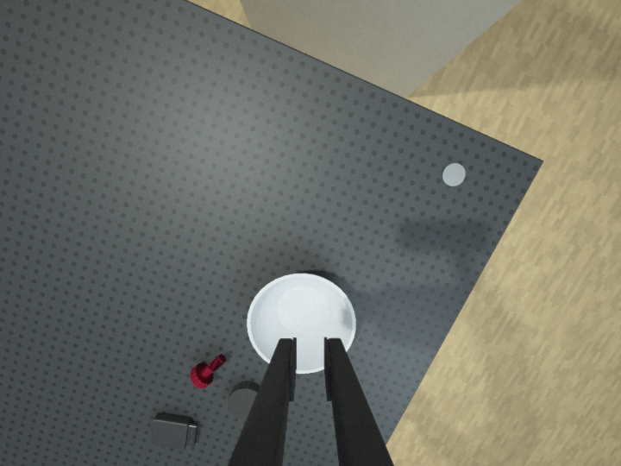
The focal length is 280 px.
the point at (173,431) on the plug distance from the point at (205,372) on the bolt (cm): 9
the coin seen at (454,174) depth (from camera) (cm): 26
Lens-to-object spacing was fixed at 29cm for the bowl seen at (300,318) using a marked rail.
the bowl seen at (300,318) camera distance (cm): 29
